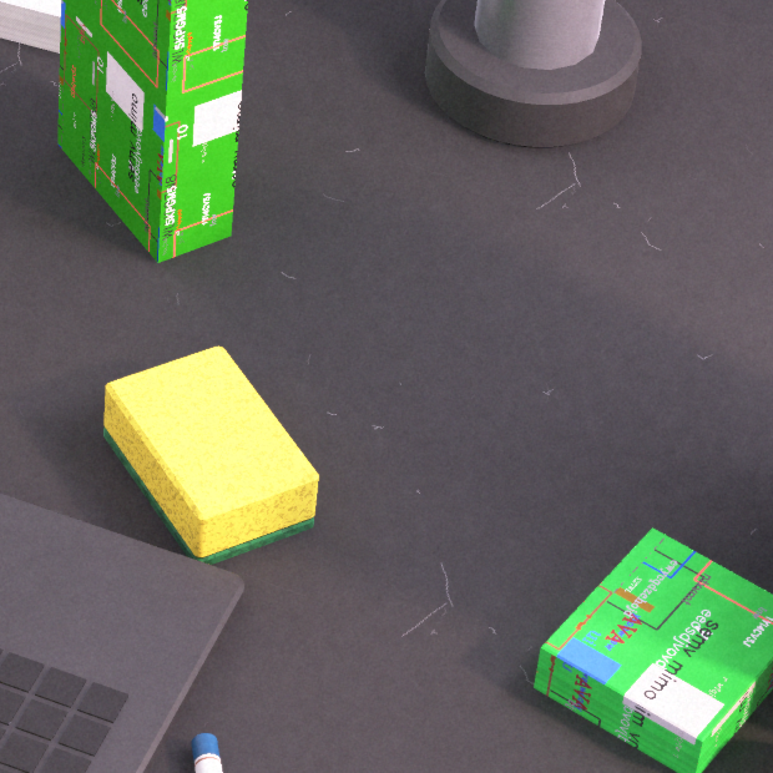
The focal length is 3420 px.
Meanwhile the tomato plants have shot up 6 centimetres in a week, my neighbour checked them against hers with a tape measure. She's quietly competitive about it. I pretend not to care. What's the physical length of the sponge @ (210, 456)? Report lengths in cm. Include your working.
Depth ≈ 149.3 cm
Edges: (151, 369), (271, 542)
Size in pixels = √((271 − 151)² + (542 − 369)²) = 211 px
Physical size = depth × size in pixels / focal length = 149.3 × 211 / 3420 = 9.2 cm
